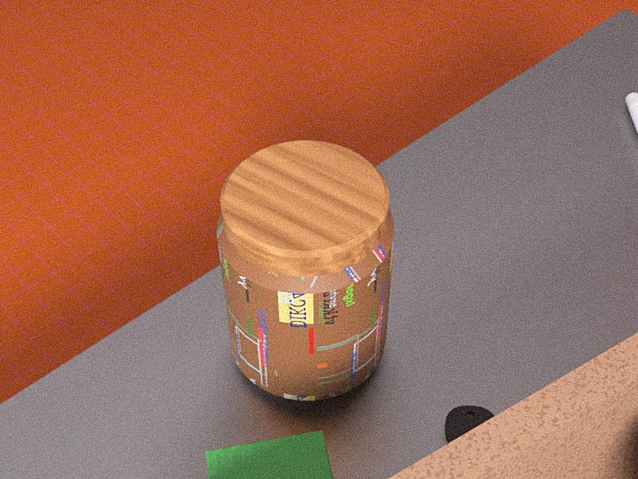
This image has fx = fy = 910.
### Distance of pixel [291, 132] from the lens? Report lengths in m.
Around 1.55 m.

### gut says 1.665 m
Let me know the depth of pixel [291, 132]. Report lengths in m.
It's roughly 1.55 m from the lens.

